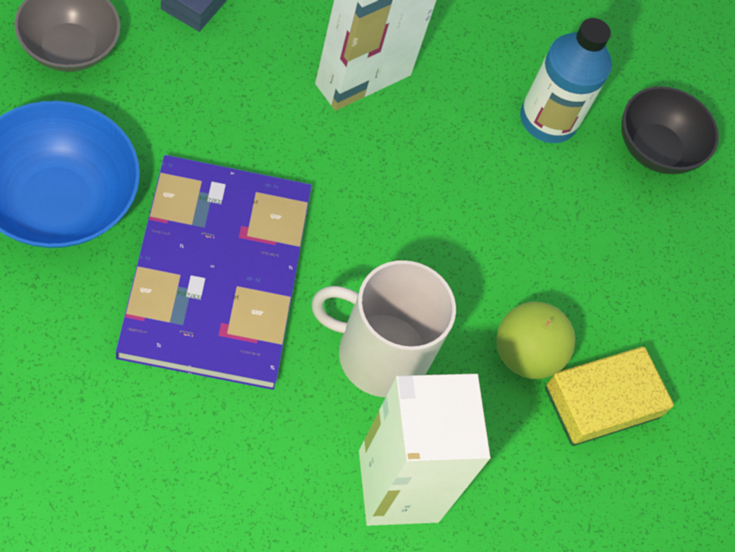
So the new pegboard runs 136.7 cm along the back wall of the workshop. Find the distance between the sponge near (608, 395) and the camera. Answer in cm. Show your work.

Actual size ≈ 10.4 cm
Endpoints: (556, 412), (660, 378)
Size in the image = √((660 - 556)² + (412 - 378)²) = 109 px
Focal length ≈ 1240 px
Depth = focal length · actual size / size in the image = 1240 · 10.4 / 109 = 118.3 cm
